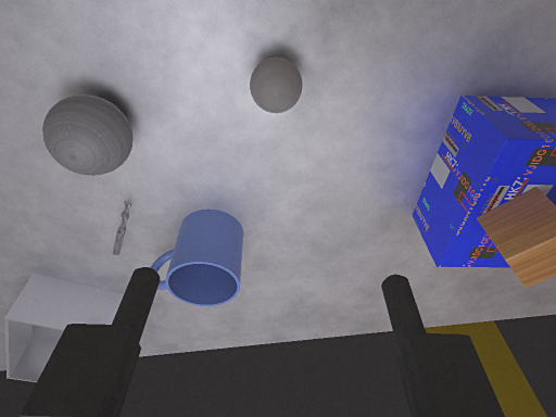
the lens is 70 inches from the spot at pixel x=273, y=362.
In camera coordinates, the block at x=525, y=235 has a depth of 8 inches.
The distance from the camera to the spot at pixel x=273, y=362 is 70 inches.
